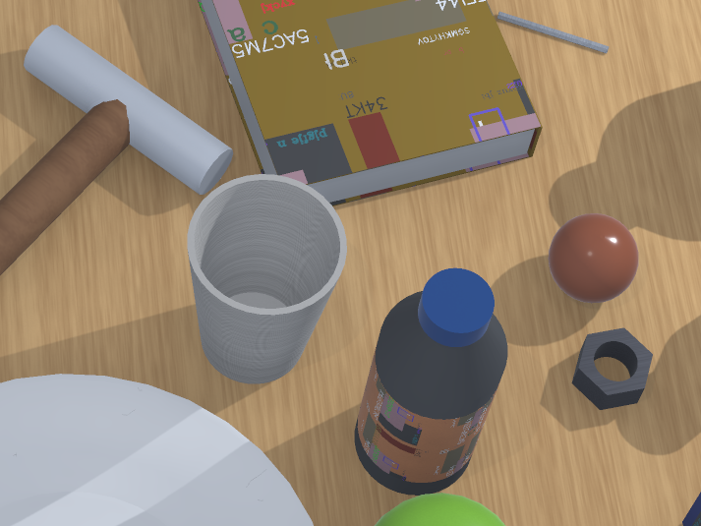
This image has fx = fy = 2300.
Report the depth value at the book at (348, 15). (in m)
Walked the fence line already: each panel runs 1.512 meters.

Approximately 1.139 metres.

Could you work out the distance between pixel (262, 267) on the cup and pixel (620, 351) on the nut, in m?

0.174 metres

